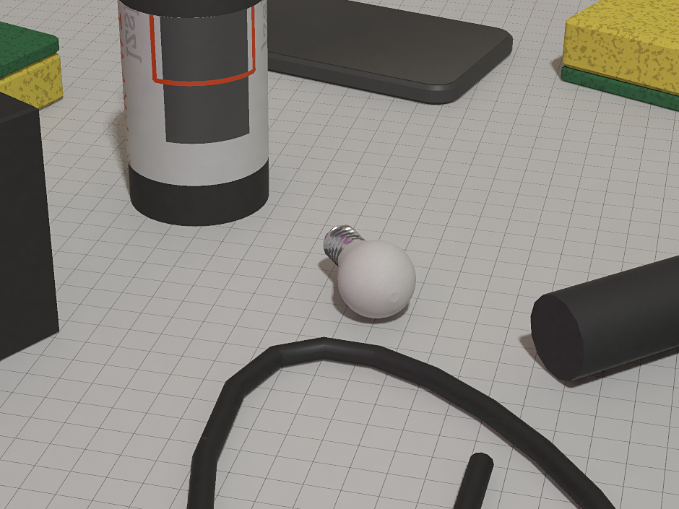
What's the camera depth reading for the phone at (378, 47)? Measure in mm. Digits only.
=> 630
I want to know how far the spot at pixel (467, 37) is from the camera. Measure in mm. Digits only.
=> 641
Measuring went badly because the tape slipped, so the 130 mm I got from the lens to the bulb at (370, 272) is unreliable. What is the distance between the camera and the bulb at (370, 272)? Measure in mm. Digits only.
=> 445
